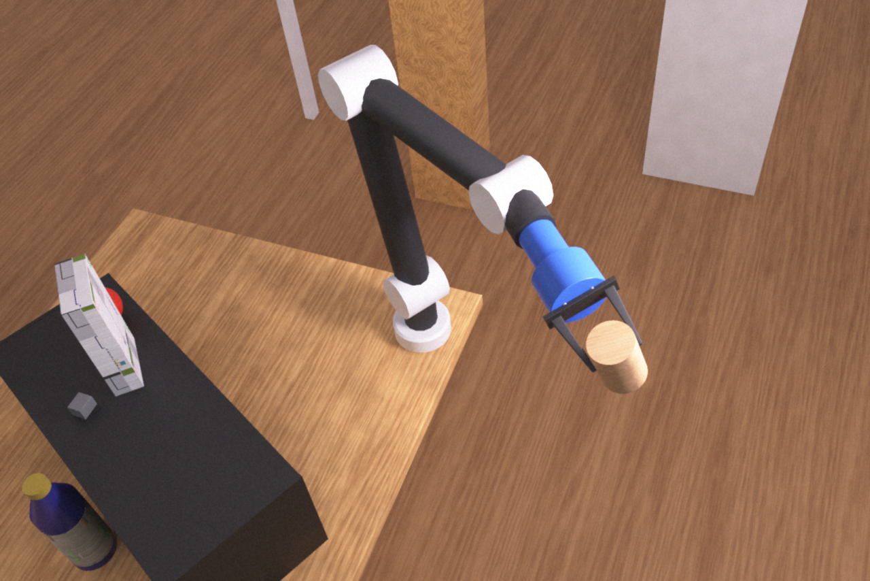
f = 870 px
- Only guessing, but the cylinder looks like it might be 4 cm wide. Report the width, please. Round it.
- Just about 5 cm.
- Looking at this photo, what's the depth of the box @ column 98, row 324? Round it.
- 105 cm from the camera.
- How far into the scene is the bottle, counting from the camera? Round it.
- The depth is 110 cm.
